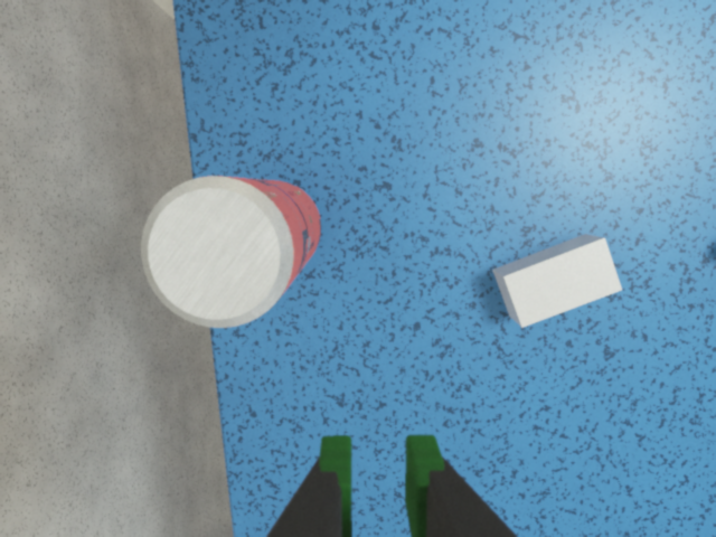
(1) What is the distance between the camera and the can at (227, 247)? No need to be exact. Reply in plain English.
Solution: It's 19 centimeters away.
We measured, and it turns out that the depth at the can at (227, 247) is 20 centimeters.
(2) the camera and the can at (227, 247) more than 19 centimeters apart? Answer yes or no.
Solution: yes
